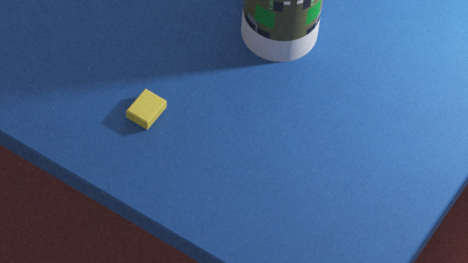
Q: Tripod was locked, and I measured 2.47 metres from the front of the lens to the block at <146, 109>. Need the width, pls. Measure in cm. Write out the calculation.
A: Depth = 247.0 cm (from the question)
Edge pixels: (135, 100), (157, 118)
Size in pixels = √((157 - 135)² + (118 - 100)²) = 28 px
Focal length ≈ 1920 px
Physical size = depth × size in pixels / focal length = 247.0 × 28 / 1920 = 3.6 cm
